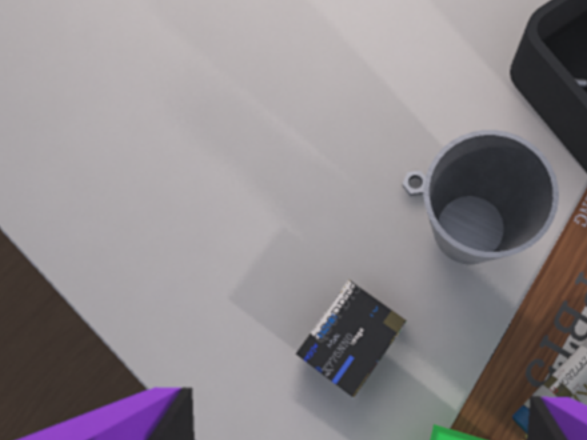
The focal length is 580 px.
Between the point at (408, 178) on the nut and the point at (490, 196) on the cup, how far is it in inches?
2.3

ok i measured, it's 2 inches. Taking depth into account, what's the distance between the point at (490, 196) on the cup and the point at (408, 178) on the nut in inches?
2

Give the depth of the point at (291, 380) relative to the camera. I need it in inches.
13.8

